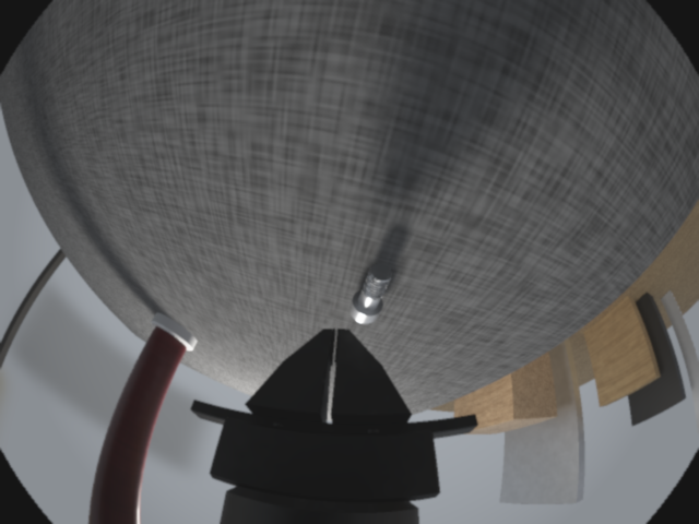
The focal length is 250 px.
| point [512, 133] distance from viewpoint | 0.07 meters |
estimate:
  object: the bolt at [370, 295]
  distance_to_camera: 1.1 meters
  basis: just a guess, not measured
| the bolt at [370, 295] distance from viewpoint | 0.13 meters |
